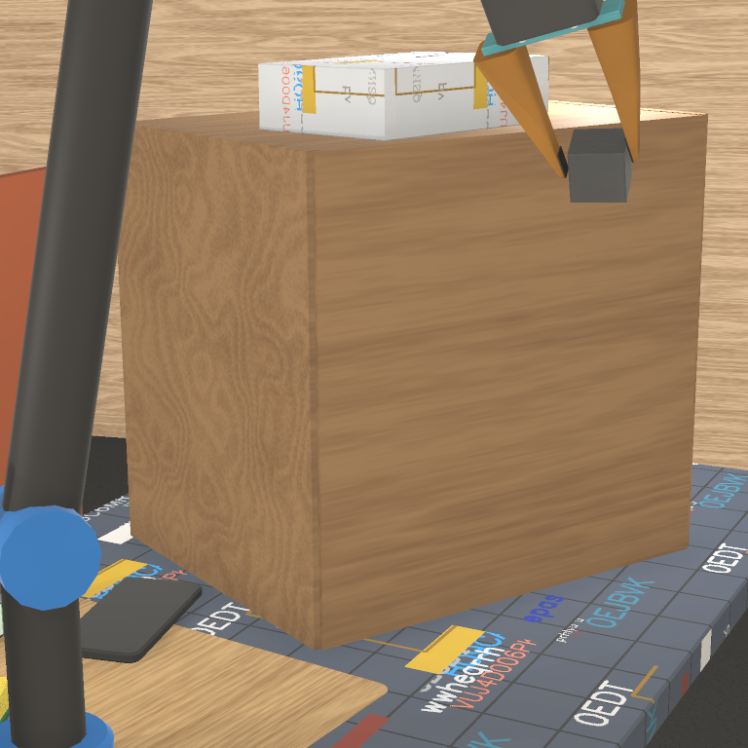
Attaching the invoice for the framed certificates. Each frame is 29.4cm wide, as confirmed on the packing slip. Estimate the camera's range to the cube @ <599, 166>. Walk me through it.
True size: about 4.0 cm
Edges: (568, 165), (630, 165)
Apparent size = 630 - 568 = 62 px
Focal length: about 1590 px
Distance from the camera = focal length * true size / apparent size = 1590 * 4.0 / 62 = 102.6 cm
